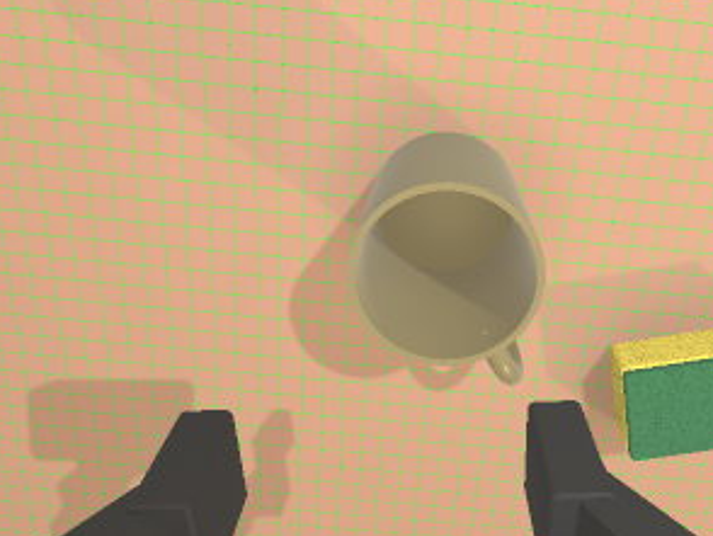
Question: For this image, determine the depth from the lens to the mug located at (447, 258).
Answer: 13.8 inches.

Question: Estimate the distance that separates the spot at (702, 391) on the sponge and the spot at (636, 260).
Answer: 3 inches.

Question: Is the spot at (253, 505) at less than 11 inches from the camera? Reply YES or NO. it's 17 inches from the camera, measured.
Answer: NO.

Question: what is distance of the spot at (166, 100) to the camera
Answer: 13.5 inches.

